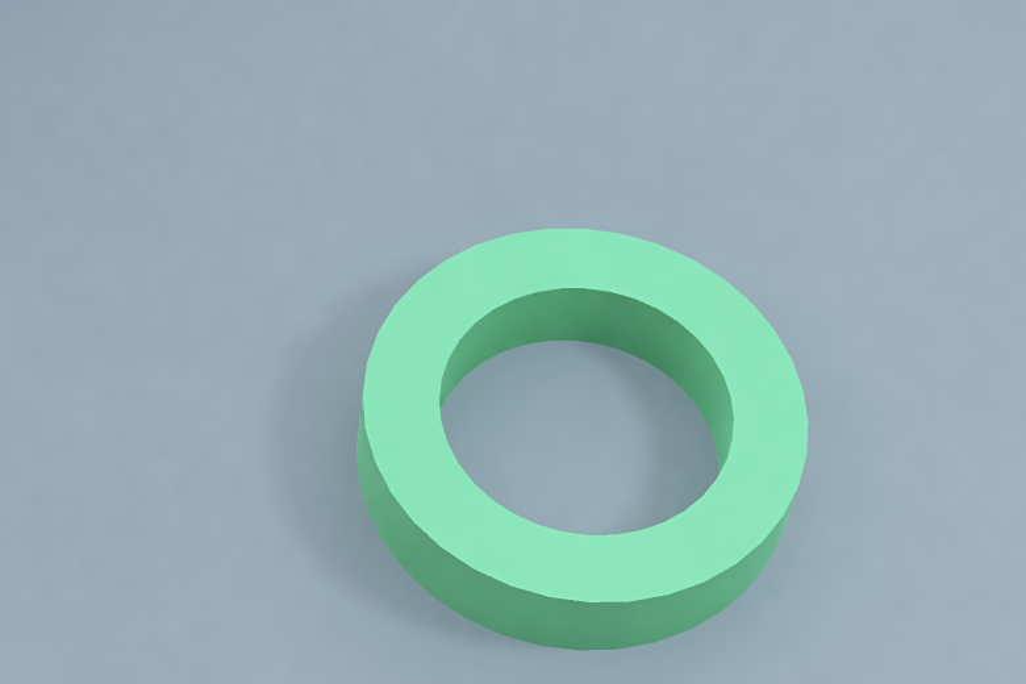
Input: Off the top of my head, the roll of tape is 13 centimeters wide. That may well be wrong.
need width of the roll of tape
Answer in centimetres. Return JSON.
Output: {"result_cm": 11}
